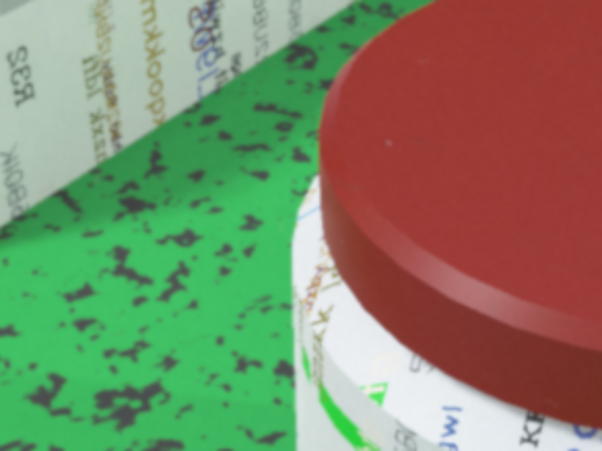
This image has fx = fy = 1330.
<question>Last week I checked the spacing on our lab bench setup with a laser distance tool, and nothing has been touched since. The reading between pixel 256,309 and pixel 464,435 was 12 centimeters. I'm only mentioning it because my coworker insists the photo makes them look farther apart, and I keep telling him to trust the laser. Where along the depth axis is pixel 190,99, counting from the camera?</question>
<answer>28.5 centimeters</answer>
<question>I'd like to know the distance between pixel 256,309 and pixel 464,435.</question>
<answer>12 centimeters</answer>
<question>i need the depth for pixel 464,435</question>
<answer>11.6 centimeters</answer>
